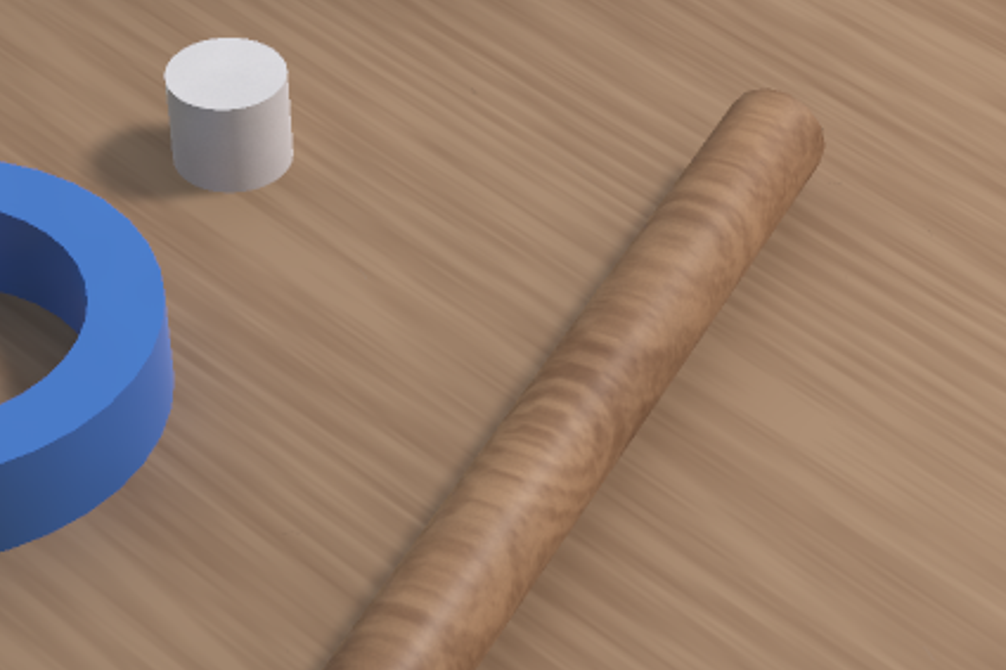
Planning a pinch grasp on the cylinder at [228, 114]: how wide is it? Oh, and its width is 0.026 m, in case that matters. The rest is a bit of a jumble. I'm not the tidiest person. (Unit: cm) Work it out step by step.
True size = 2.6 cm, as given
So the width is 2.6 cm.
